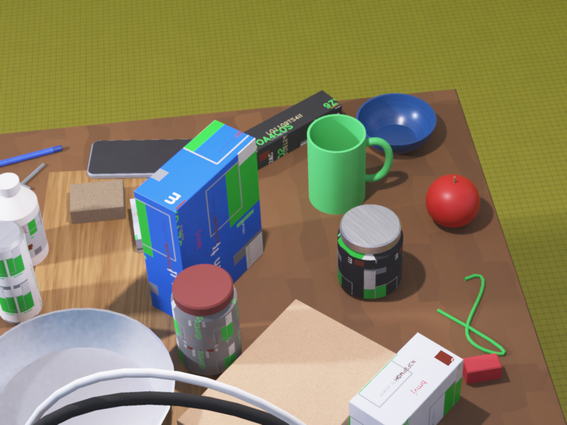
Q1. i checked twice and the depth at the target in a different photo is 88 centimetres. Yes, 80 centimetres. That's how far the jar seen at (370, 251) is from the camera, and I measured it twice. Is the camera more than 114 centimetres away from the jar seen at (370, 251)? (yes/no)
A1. No

